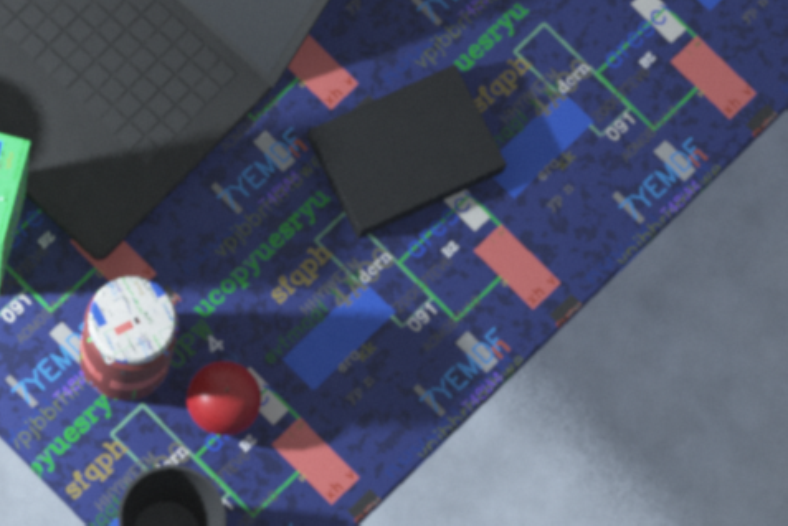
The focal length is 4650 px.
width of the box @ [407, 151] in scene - 0.14 m
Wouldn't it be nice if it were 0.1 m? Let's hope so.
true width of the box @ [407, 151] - 0.14 m
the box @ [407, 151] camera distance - 3.94 m
